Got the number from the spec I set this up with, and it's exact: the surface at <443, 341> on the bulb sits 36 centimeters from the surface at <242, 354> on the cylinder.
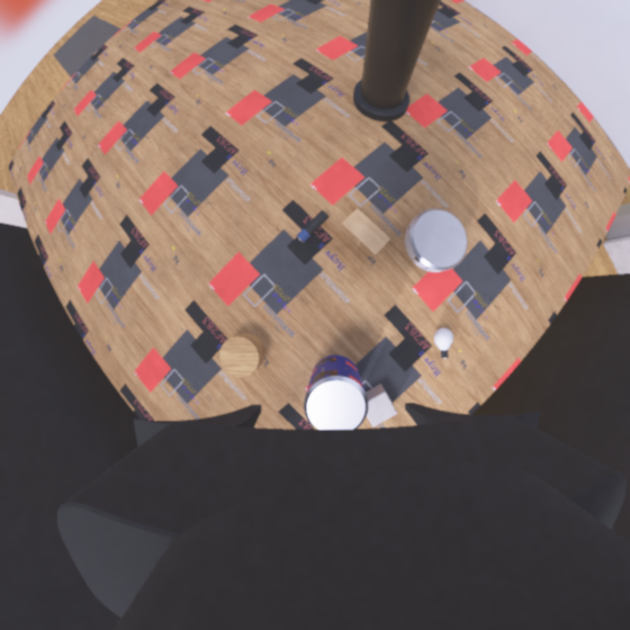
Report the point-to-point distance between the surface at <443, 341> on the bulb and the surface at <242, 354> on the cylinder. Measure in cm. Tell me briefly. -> According to the information above, 36 centimeters.
